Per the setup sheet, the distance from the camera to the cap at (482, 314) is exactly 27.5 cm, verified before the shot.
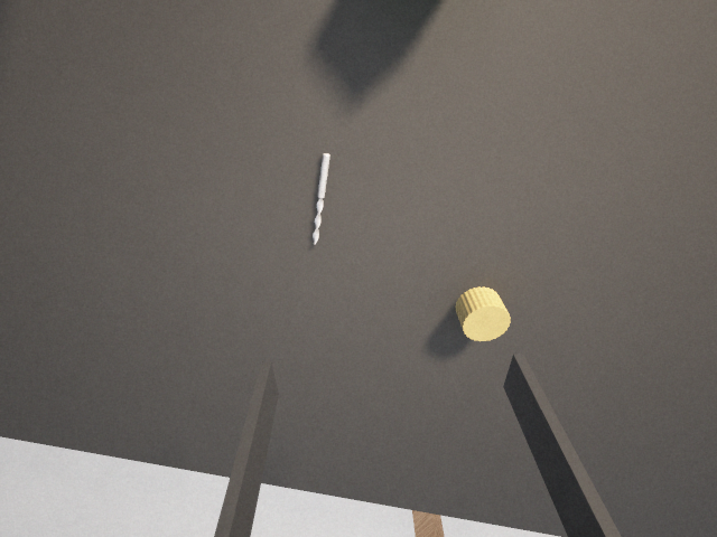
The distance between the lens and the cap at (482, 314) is 27.5 cm.
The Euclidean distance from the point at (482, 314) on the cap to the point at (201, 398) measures 29.1 cm.
